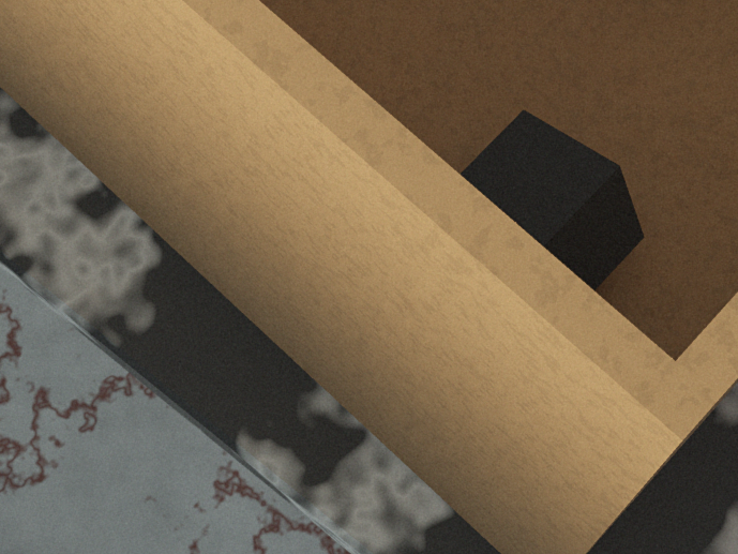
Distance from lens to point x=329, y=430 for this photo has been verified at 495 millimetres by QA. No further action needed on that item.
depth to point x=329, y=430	495 millimetres.
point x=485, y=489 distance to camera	403 millimetres.
